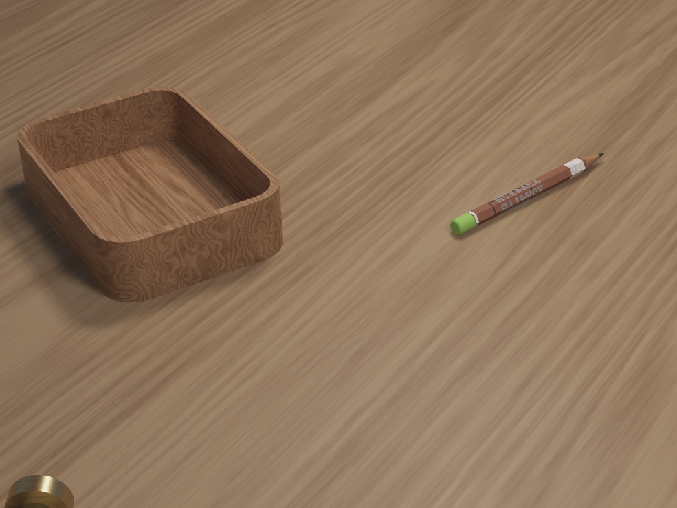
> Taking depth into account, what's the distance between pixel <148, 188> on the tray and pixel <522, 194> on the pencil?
Close to 23.7 cm.
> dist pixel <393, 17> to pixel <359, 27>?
3.2 cm or so.
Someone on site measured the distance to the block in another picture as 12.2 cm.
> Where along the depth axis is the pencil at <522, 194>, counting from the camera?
It's roughly 86.3 cm from the lens.
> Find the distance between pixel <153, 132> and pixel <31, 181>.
About 10.1 cm, straight-line.
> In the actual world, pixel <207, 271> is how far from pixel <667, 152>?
31.9 cm or so.
